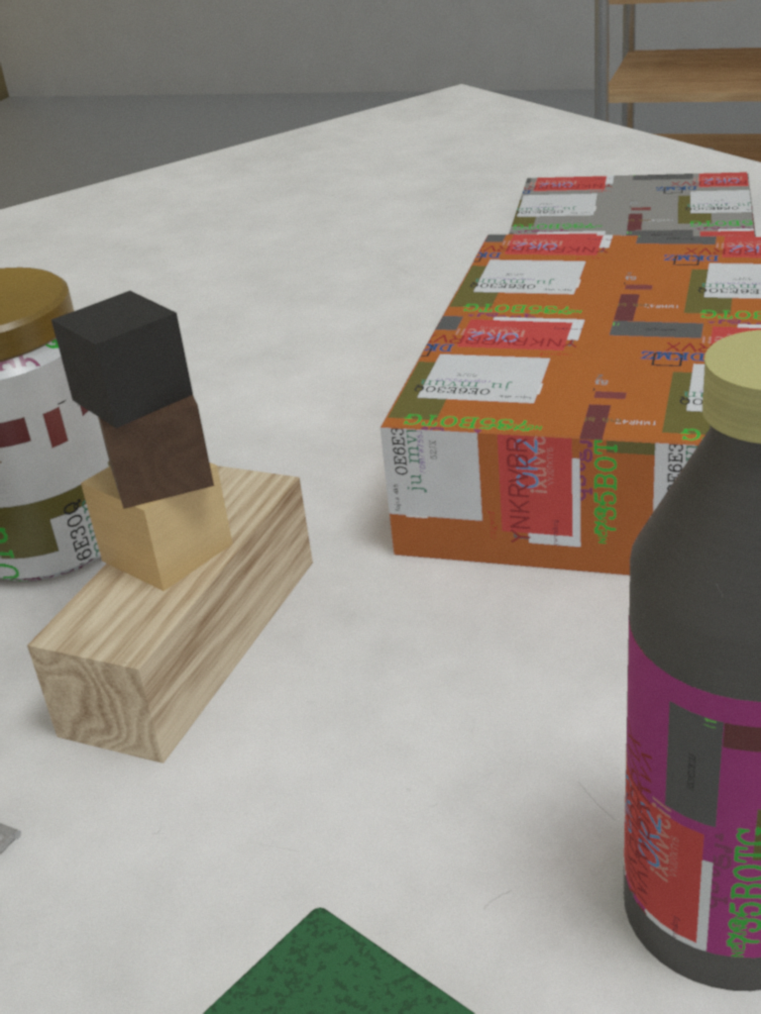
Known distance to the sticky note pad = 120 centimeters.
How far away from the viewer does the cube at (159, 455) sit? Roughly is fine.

43 centimeters

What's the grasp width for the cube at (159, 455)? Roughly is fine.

3 centimeters

